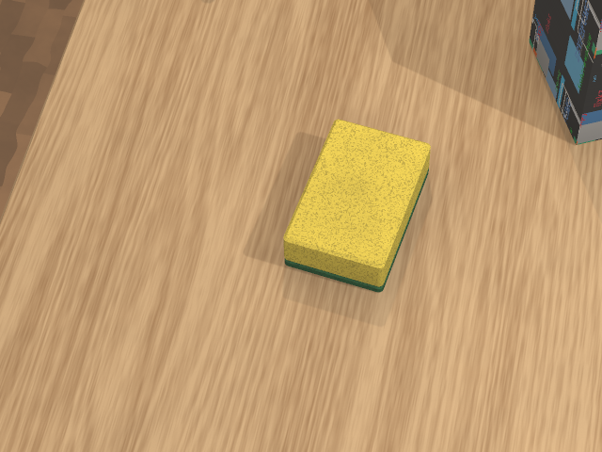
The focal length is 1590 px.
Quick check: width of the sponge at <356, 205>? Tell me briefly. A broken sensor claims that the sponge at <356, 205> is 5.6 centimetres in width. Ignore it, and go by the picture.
Approximately 7 centimetres.
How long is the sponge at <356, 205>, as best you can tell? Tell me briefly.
10.5 centimetres.
